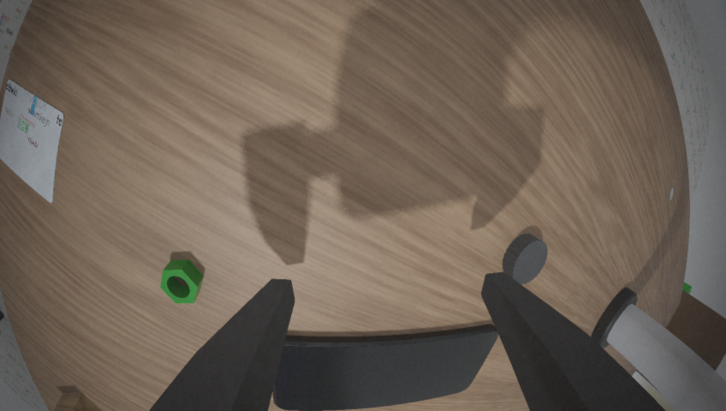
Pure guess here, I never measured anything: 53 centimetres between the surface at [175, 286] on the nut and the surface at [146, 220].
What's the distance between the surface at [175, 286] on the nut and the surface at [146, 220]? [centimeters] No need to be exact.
Estimated: 4 centimetres.
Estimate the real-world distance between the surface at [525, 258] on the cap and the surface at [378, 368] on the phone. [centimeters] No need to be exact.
Somewhere around 11 centimetres.
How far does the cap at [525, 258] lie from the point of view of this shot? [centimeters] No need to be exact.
About 14 centimetres from the camera.
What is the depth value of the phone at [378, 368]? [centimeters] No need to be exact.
Estimated at 15 centimetres.
